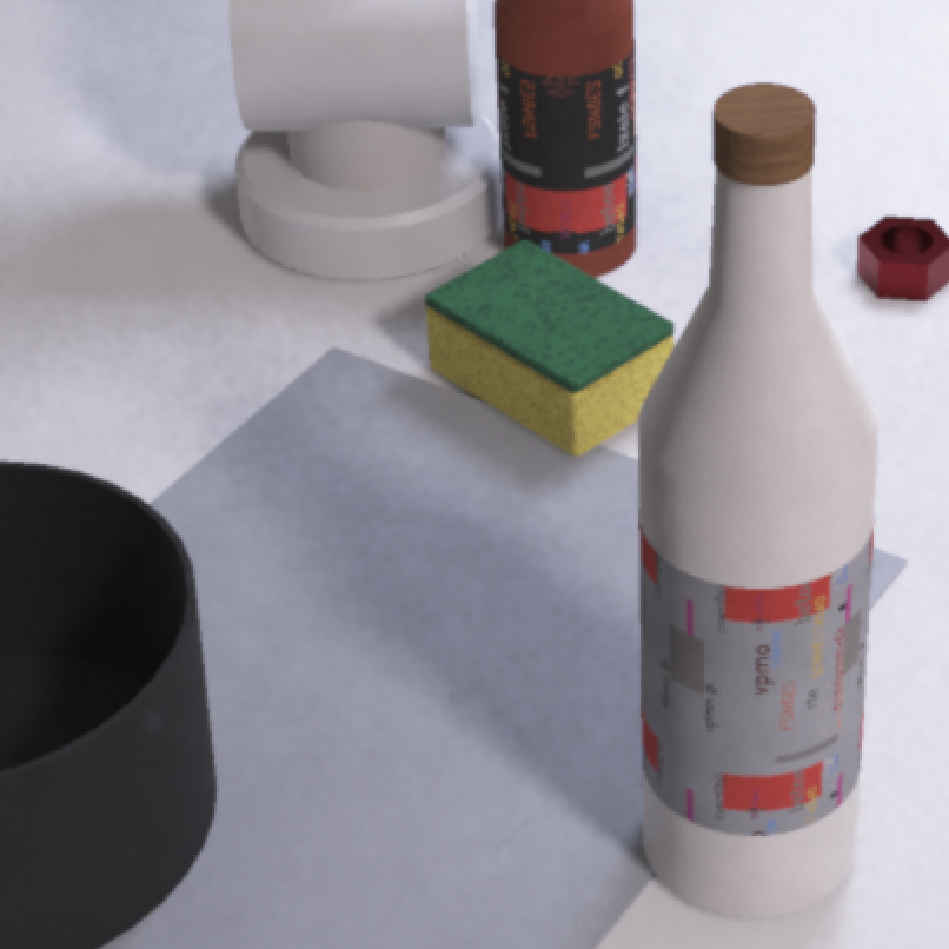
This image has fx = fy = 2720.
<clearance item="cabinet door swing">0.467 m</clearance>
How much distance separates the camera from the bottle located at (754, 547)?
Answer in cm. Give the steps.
Physical size ≈ 7.4 cm
Edge pixels: (639, 500), (874, 500)
Size in pixels = 874 - 639 = 235 px
Depth = focal length × physical size / size in pixels = 2720 × 7.4 / 235 = 85.7 cm
